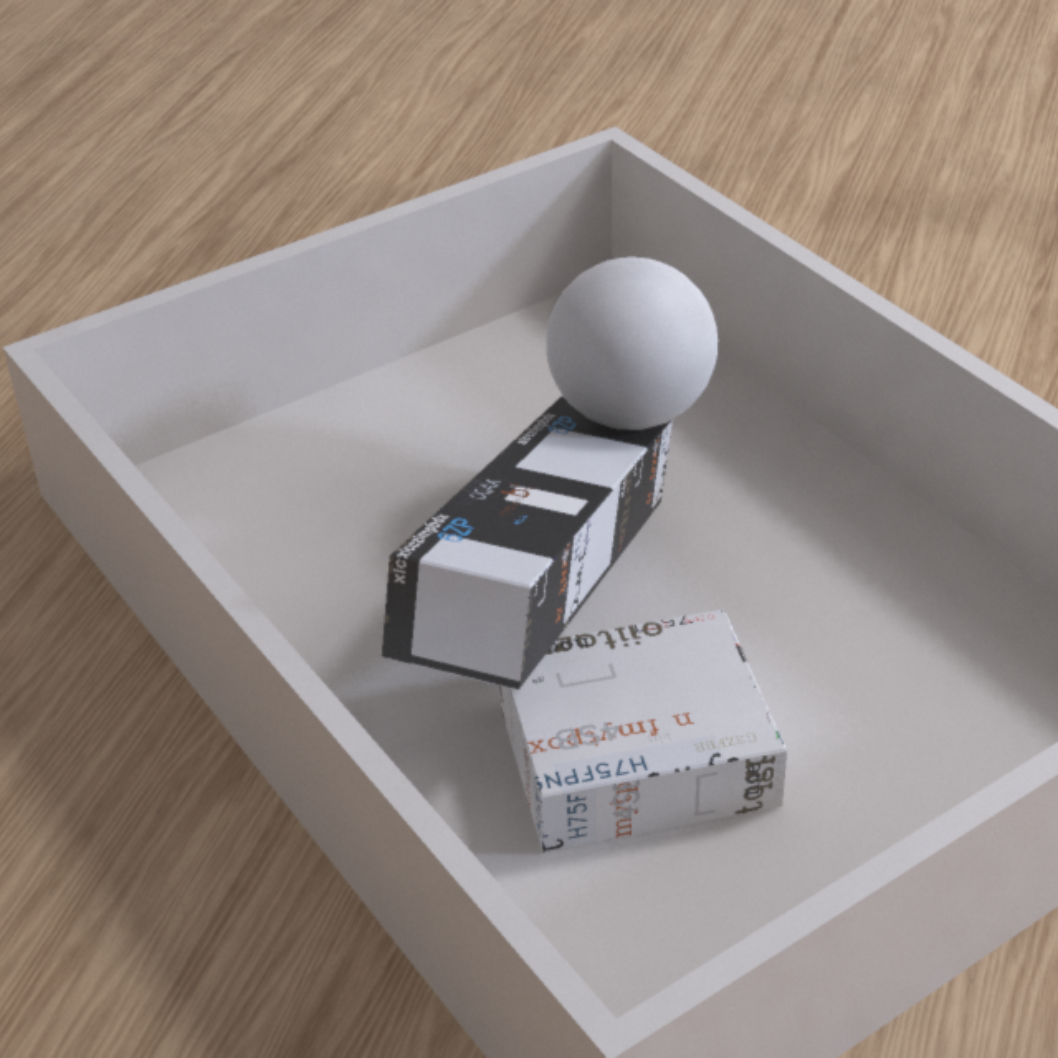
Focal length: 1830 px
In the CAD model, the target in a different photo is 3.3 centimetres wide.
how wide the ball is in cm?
6.5 cm
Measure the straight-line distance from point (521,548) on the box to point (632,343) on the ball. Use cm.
11.4 cm
